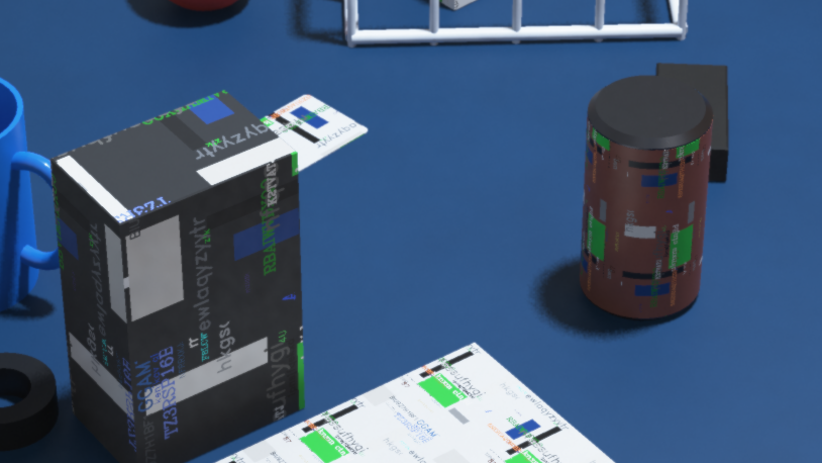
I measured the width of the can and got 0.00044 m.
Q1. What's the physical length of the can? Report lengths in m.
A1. Estimated 0.13 m.

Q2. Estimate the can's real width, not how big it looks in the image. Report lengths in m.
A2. That 0.00044 m doesn't fit this picture. I'd estimate 0.06 m.

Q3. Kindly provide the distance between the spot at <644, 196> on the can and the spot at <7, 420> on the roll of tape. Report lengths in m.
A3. Just about 0.35 m.

